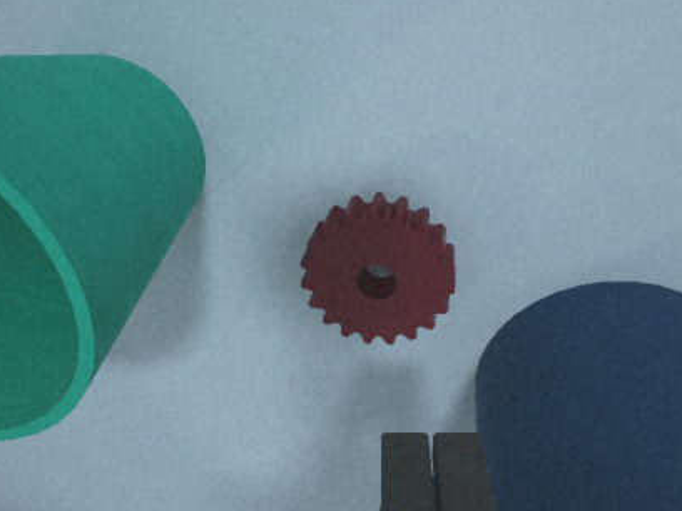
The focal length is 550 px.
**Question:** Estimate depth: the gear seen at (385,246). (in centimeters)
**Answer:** 16.1

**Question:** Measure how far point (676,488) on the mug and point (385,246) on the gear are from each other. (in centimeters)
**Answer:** 9.3

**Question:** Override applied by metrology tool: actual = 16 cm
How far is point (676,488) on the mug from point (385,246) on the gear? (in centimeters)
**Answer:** 16

